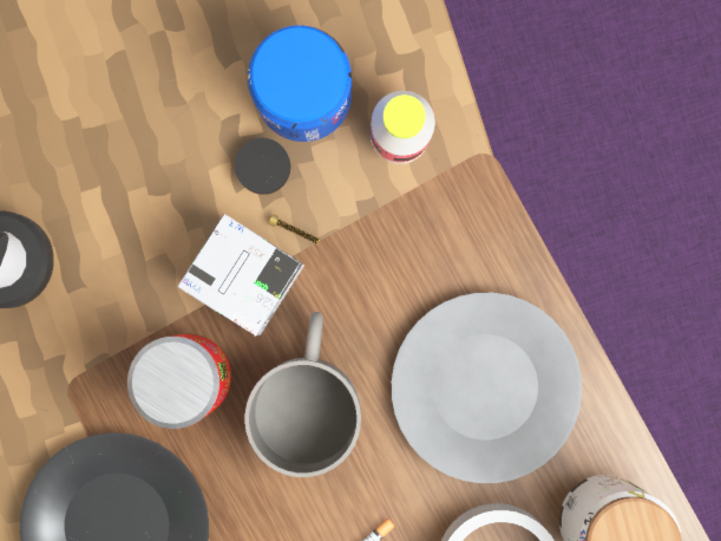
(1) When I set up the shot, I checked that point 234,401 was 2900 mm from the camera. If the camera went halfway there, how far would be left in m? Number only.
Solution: 1.45
